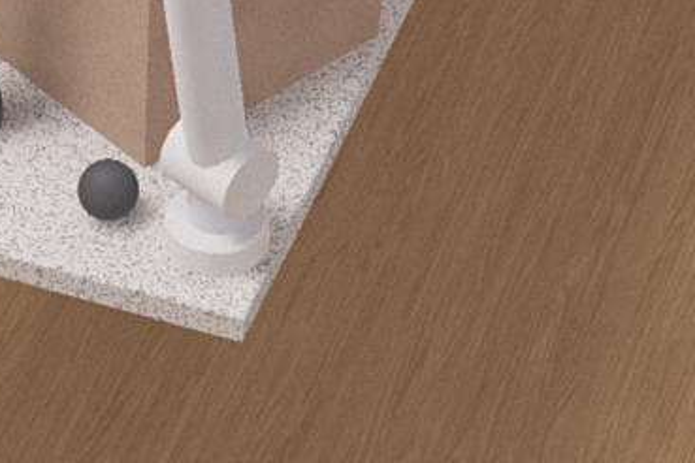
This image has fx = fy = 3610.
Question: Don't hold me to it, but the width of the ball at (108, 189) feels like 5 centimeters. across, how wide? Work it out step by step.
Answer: Depth ≈ 322.2 cm
Edges: (78, 190), (138, 190)
Size in the image = 138 − 78 = 60 px
Physical size = depth × size in the image ÷ focal length = 322.2 × 60 ÷ 3610 = 5.4 cm
